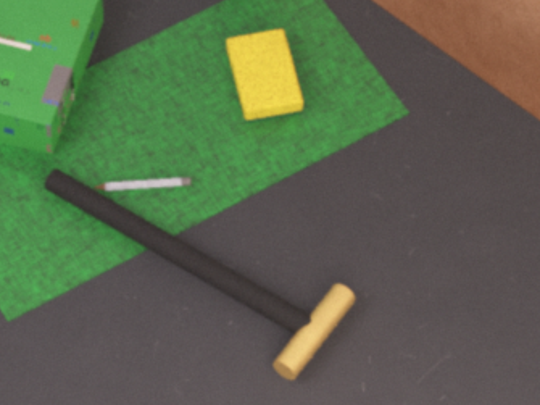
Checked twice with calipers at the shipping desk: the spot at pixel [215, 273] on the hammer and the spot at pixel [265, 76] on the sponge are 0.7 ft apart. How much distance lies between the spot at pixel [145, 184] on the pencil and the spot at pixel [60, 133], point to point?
0.3 ft.
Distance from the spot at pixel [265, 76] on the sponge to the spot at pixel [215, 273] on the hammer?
0.7 ft.
